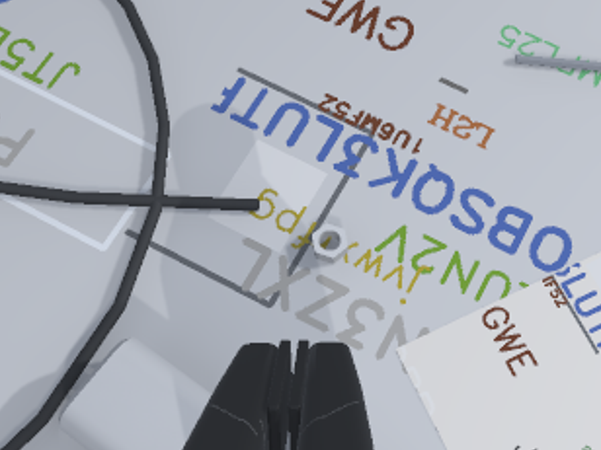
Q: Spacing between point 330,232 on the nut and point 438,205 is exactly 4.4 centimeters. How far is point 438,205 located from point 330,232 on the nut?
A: 4.4 centimeters, going by the figure you gave.
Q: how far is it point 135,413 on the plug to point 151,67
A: It comes to 14.6 centimeters.
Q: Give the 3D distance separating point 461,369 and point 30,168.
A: Straight line: 18.2 centimeters.
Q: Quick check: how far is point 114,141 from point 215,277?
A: It comes to 7.1 centimeters.
